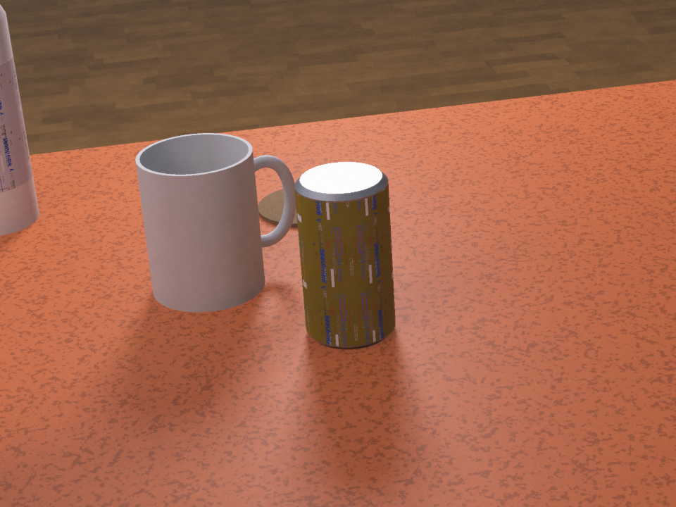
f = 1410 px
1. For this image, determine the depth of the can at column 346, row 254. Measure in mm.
978
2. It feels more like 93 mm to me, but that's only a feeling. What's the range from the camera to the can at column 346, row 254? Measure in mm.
978
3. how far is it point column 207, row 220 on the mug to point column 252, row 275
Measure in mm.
67
